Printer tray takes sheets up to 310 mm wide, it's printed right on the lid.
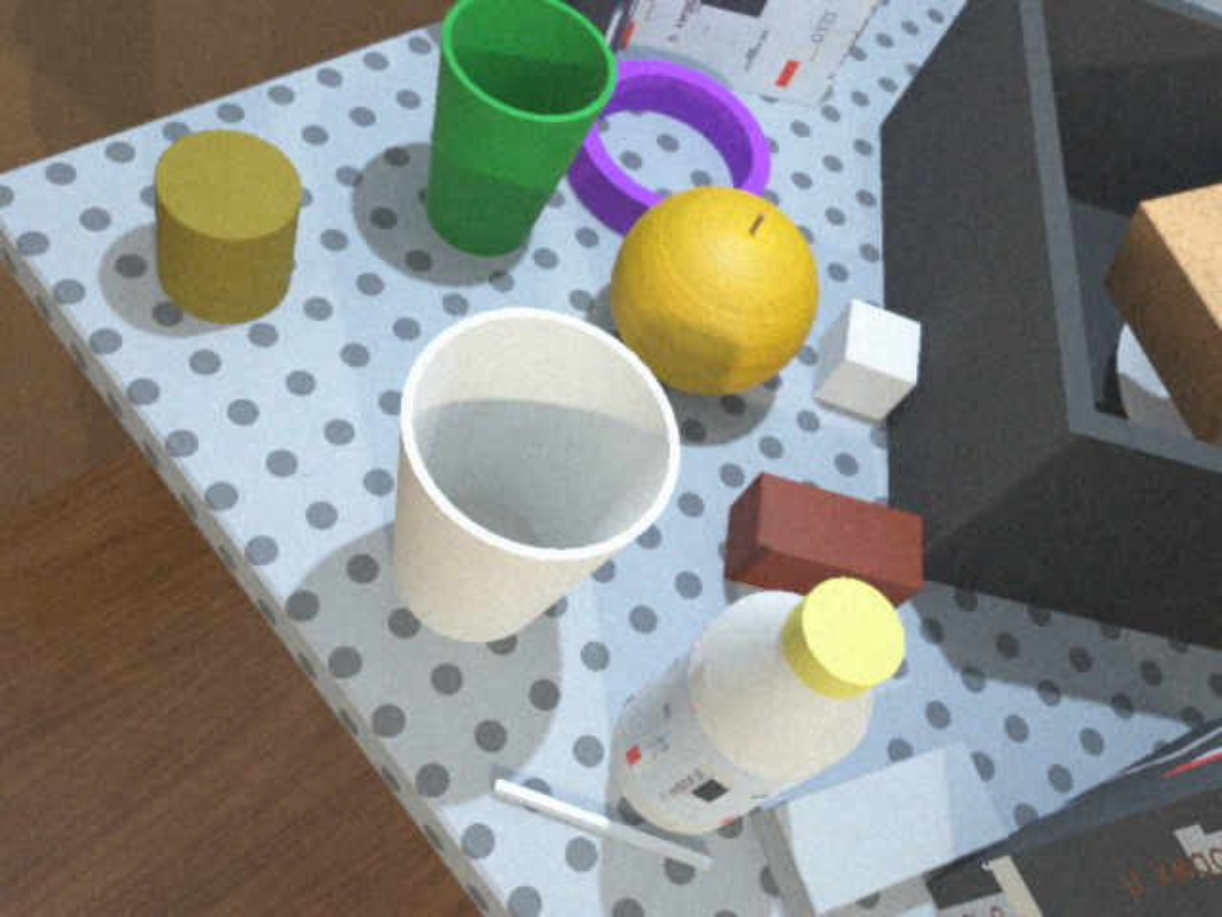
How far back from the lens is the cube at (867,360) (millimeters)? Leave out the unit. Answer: 498
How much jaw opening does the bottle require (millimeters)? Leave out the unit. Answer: 51
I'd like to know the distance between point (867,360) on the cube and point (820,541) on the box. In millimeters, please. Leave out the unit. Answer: 94
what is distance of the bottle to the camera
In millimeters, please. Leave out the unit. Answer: 330
